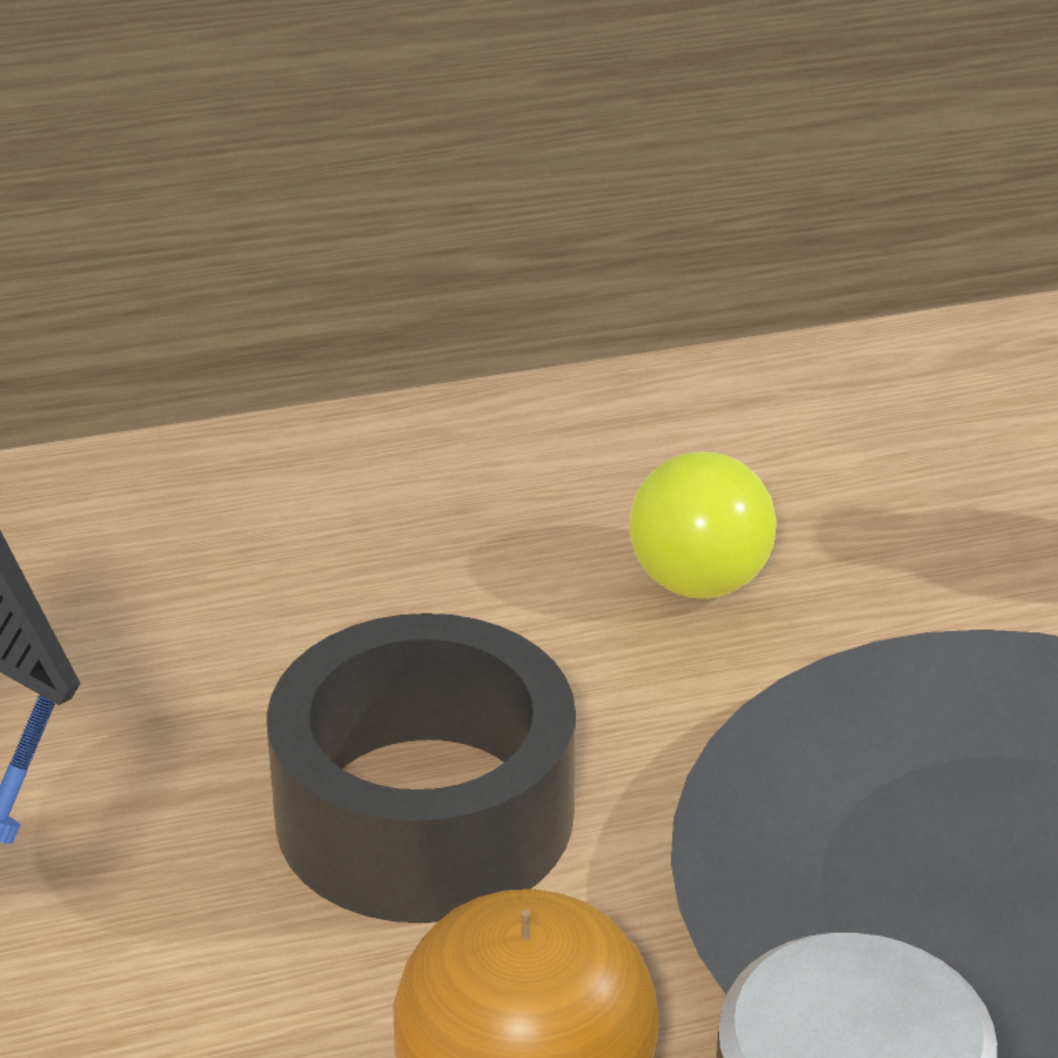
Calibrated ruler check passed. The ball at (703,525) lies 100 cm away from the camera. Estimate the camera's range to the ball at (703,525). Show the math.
Distance from the camera: about 100.0 cm (from the question)
Answer: 100.0 cm
